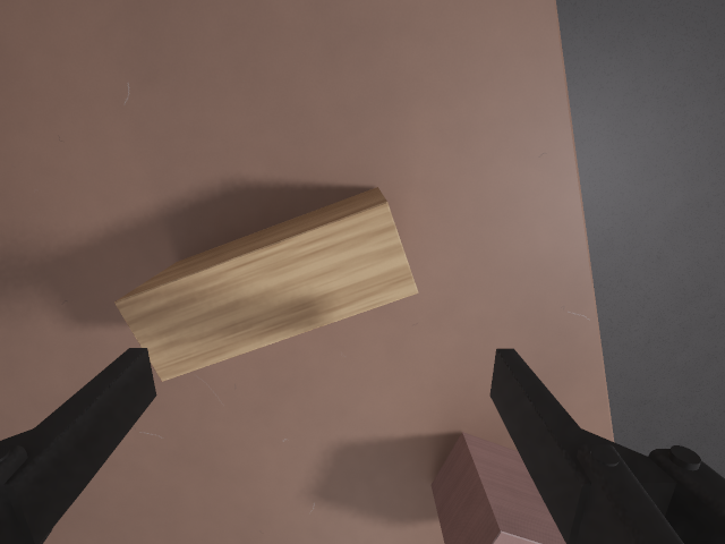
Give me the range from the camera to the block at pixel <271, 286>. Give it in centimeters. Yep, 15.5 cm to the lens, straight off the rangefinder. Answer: 15.5 cm
